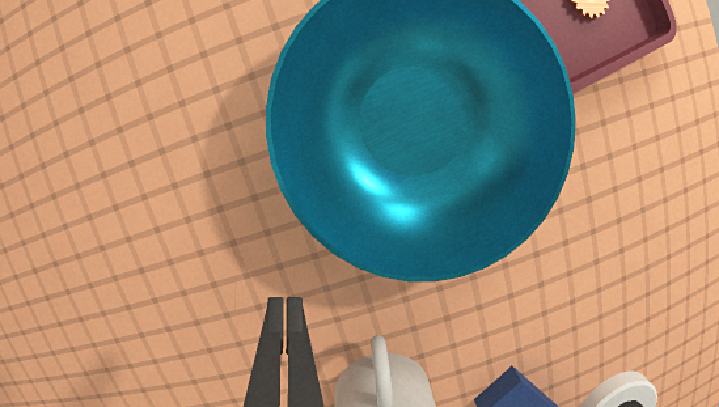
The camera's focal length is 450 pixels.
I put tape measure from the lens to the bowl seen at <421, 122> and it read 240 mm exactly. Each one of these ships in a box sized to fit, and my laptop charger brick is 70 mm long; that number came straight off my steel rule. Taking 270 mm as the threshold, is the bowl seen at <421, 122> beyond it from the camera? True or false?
False.
